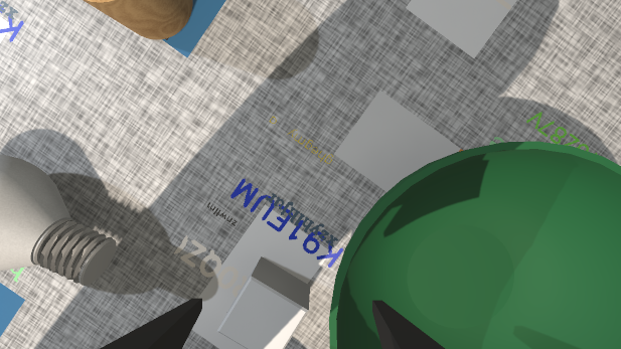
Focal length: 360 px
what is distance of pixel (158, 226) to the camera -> Depth: 210 millimetres.
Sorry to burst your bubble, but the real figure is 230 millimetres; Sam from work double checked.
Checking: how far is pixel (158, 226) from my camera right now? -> 230 millimetres.
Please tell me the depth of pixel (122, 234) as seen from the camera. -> The camera is 231 millimetres from pixel (122, 234).
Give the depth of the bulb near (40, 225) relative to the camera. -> The camera is 187 millimetres from the bulb near (40, 225).
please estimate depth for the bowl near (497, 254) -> 221 millimetres.
